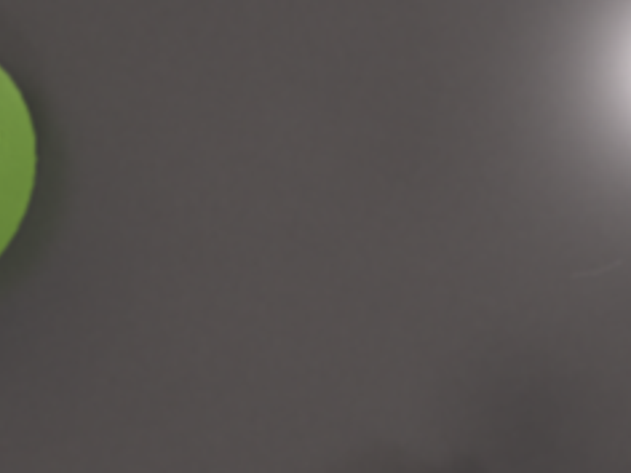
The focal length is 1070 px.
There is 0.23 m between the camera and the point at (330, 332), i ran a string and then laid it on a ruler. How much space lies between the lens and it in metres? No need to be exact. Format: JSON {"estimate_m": 0.23}
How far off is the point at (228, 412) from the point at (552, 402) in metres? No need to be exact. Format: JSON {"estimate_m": 0.07}
